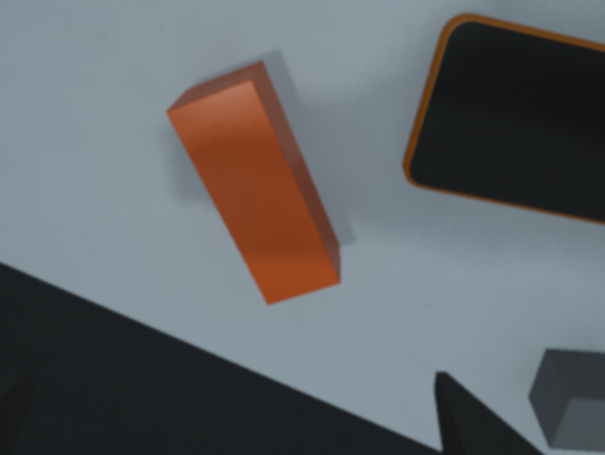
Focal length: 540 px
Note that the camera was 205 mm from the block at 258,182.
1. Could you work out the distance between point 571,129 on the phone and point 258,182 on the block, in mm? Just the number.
128
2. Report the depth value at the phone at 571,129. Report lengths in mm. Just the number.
212
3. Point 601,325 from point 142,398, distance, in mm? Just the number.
1216
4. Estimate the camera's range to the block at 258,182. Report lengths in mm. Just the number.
205
